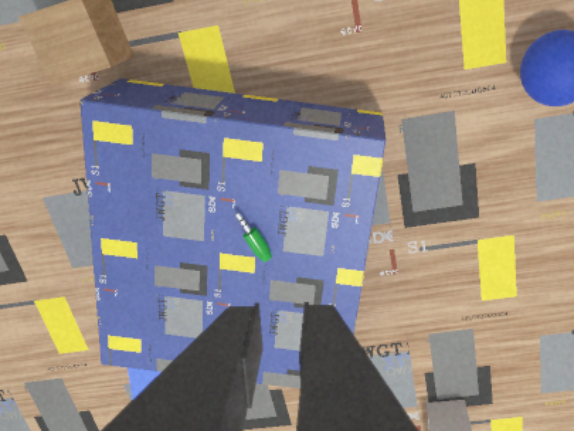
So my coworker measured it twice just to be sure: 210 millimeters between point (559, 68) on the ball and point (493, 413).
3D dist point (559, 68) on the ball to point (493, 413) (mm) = 210
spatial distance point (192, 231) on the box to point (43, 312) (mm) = 137
